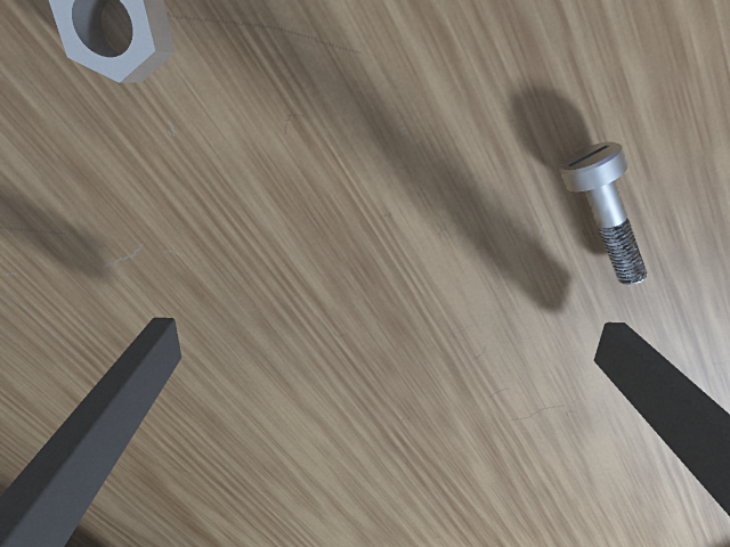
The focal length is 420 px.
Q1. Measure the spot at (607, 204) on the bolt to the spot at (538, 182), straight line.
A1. 1.4 cm

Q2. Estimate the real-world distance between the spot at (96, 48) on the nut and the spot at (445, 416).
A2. 11.7 cm

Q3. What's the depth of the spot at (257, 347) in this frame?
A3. 11.1 cm

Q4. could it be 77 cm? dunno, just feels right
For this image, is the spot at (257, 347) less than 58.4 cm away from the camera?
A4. yes

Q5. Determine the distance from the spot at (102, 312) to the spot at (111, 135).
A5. 4.6 cm

